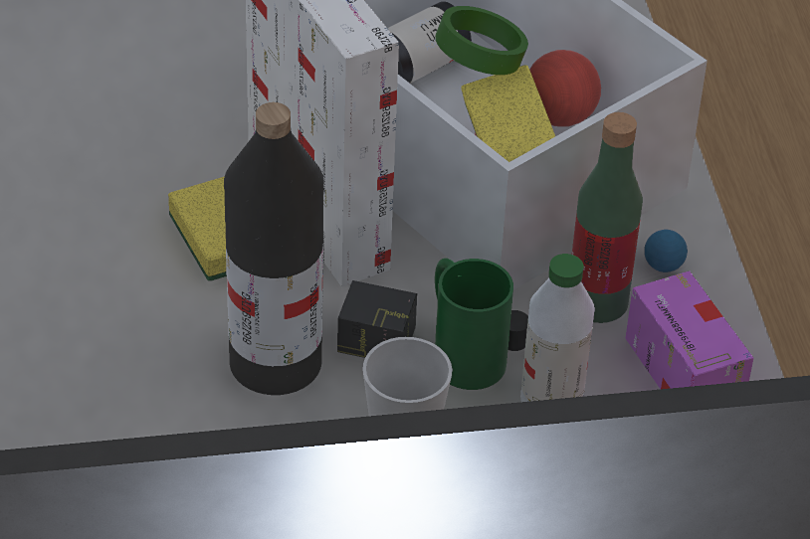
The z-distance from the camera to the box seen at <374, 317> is 2.18 m.
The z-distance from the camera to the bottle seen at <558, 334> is 2.07 m.
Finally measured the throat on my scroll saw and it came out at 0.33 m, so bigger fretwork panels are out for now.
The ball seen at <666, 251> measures 0.04 m across.
